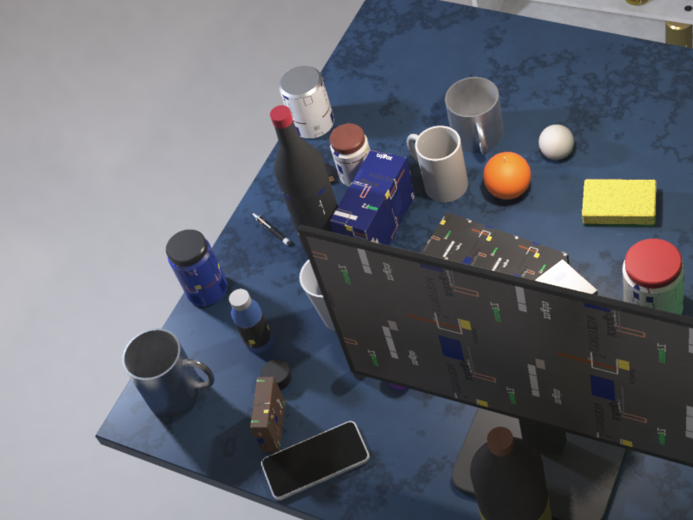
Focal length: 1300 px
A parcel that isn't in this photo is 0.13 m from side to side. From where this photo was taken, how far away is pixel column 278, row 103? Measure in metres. 3.5
